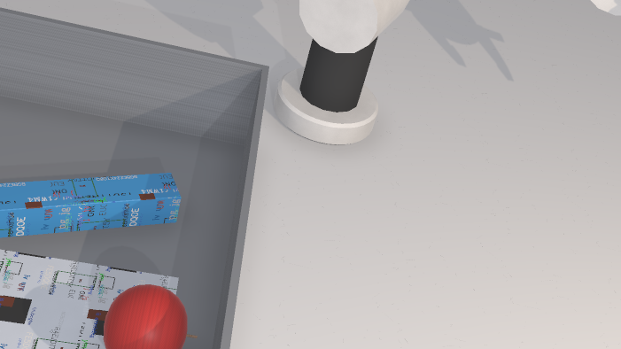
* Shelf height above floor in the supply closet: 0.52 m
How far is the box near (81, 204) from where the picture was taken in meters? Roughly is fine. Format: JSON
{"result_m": 1.09}
